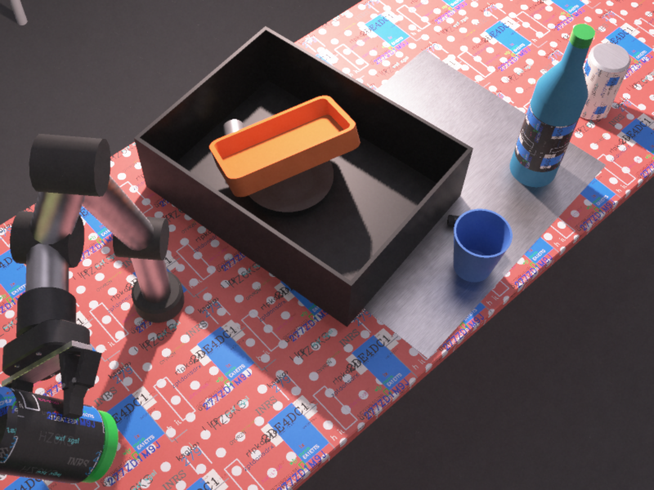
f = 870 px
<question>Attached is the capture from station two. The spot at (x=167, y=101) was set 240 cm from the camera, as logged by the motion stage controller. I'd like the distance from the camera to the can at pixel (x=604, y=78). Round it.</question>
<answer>Approximately 142 cm</answer>
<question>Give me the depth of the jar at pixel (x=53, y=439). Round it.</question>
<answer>Approximately 78 cm</answer>
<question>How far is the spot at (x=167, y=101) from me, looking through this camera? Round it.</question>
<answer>240 cm</answer>
